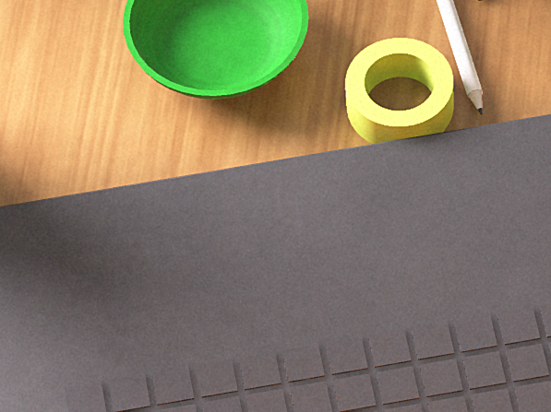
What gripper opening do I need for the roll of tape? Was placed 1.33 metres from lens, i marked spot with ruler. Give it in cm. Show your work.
Distance: about 133.0 cm (from the question)
Edges: (346, 97), (452, 79)
Size in the image = sqrt((452 - 346)^2 + (97 - 79)^2) = 108 px
Focal length: about 4080 px
Physical size = distance * size in the image / focal length = 133.0 * 108 / 4080 = 3.5 cm
